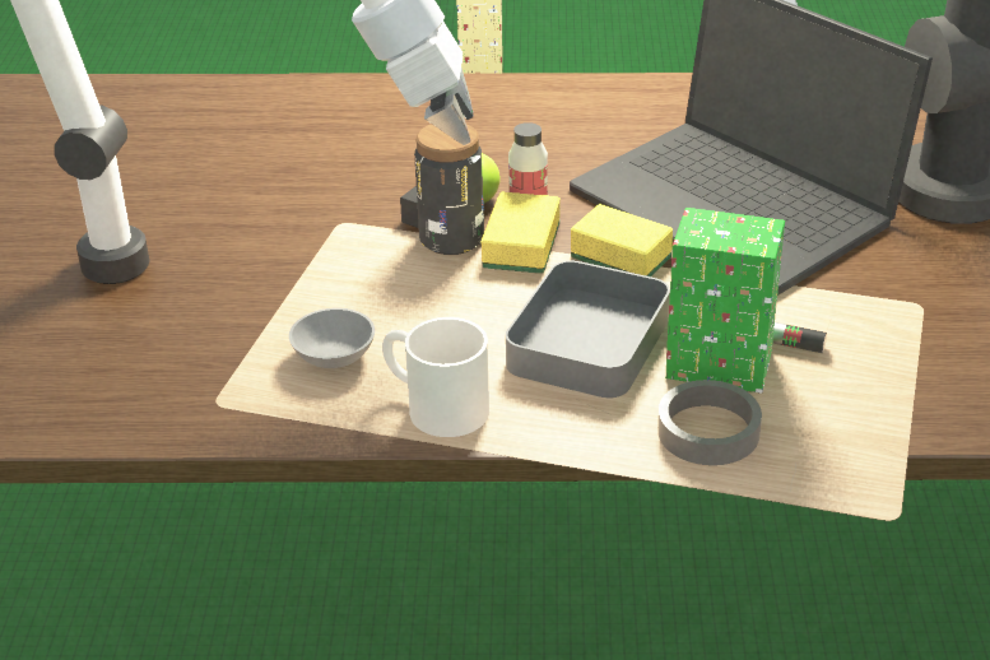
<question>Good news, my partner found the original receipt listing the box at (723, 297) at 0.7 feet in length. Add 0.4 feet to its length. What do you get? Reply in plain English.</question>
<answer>That would be 1.1 feet.</answer>
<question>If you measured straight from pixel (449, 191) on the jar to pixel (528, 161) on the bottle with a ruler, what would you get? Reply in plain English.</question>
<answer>I get 0.5 feet.</answer>
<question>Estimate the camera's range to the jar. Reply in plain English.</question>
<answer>The camera is 7 feet from the jar.</answer>
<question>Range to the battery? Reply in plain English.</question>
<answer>Depth: 6.6 feet.</answer>
